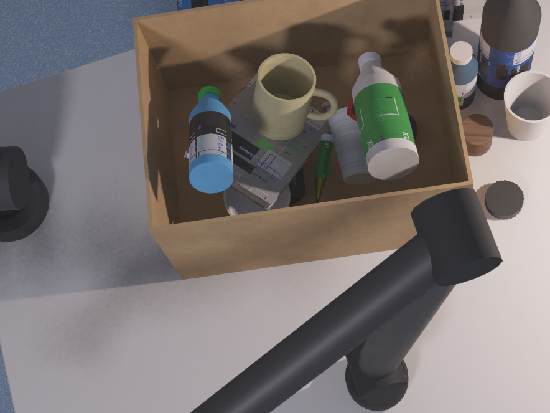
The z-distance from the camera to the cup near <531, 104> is 1.63 m.
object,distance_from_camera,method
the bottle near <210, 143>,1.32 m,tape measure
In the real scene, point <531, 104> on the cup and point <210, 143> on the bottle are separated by 0.46 m, point to point.
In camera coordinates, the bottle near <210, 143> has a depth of 1.32 m.
